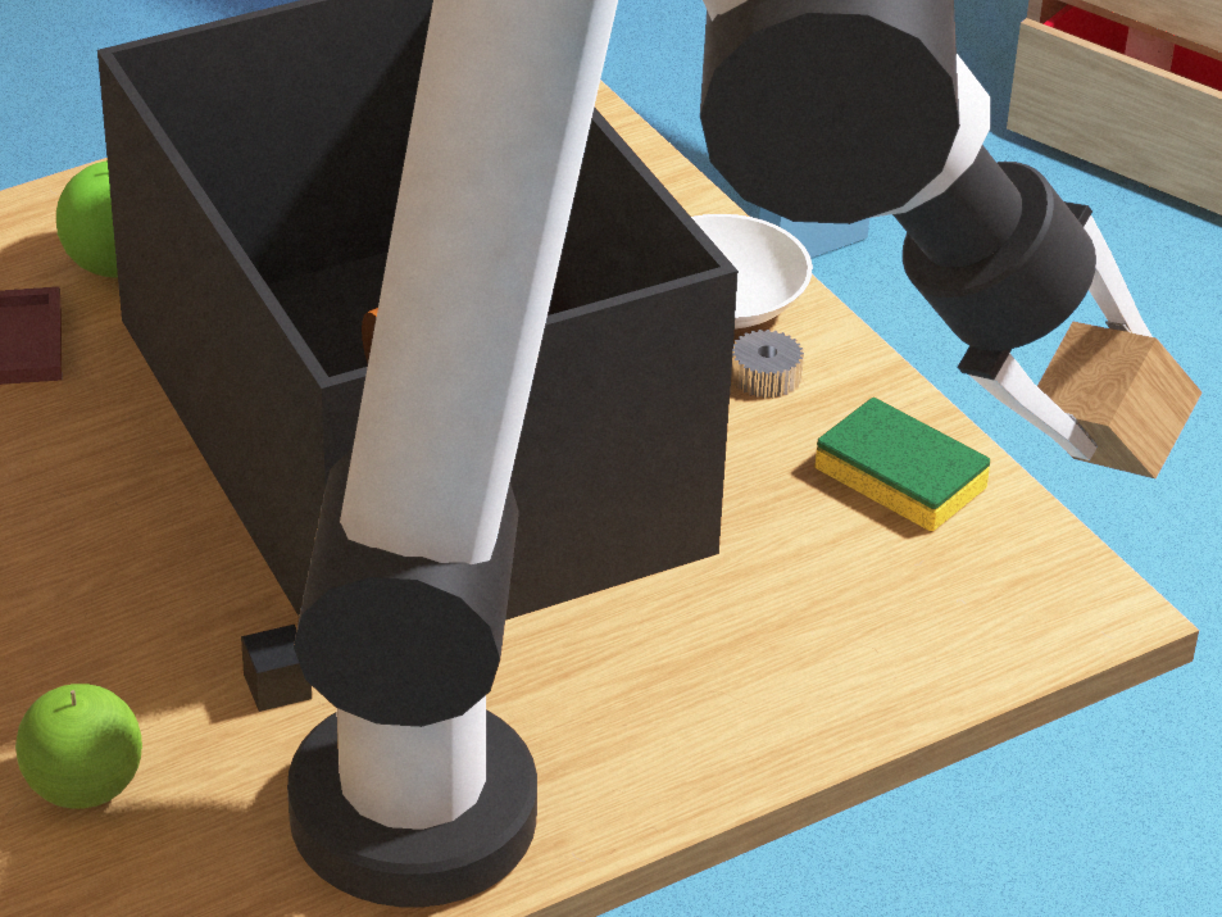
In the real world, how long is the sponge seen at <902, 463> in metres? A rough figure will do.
About 0.1 m.
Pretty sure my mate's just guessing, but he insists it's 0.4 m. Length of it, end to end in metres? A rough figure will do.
Roughly 0.1 m.
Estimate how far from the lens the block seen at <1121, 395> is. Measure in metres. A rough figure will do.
Maybe 1.5 m.
